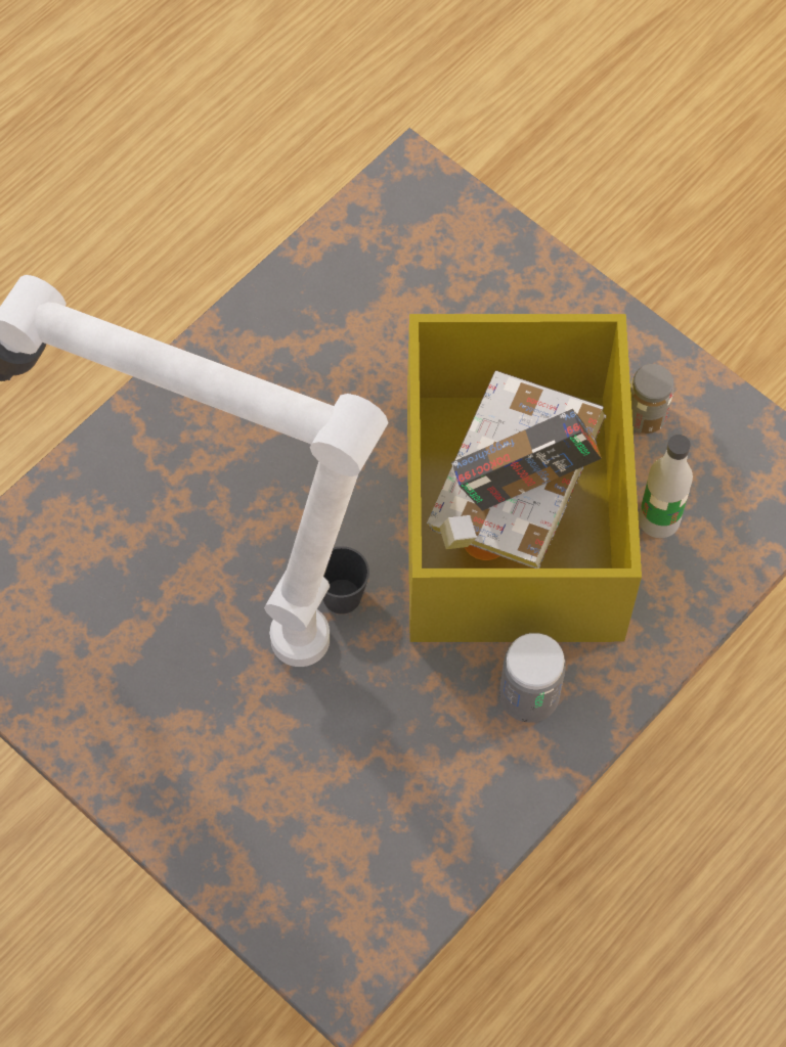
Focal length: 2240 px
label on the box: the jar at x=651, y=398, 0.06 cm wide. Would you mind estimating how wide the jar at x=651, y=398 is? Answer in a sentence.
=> That 0.06 cm doesn't fit this picture. I'd estimate 0.06 m.
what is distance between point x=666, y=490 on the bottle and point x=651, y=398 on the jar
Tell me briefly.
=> Straight line: 0.17 m.
